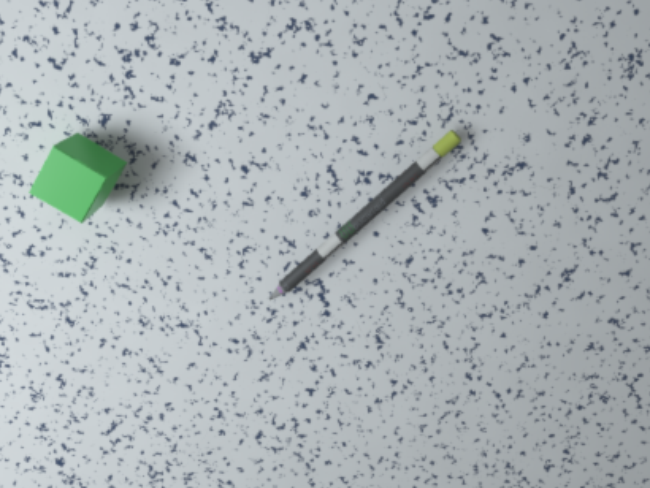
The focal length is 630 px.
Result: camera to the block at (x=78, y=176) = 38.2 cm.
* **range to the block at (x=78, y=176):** 38.2 cm
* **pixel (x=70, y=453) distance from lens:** 50.9 cm
